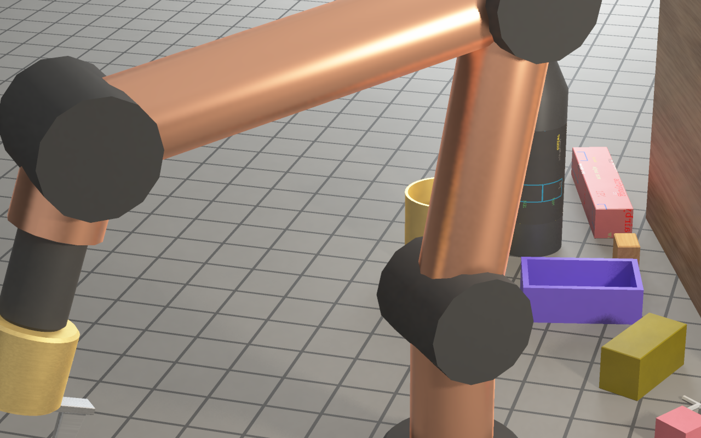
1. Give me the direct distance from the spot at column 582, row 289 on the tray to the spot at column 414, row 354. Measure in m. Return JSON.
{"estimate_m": 0.37}
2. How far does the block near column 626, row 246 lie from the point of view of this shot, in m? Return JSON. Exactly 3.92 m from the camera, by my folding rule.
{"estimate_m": 3.92}
